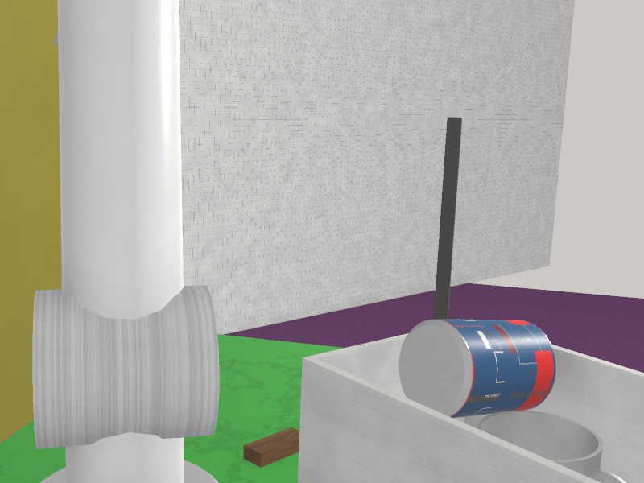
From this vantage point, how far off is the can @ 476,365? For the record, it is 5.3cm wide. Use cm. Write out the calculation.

Real span = 5.3 cm (as stated)
Edge pixels: (477, 319), (477, 414)
Apparent span = 414 − 319 = 95 px
Focal length ≈ 830 px
Depth = focal length × real span ÷ apparent span = 830 × 5.3 ÷ 95 = 46.3 cm
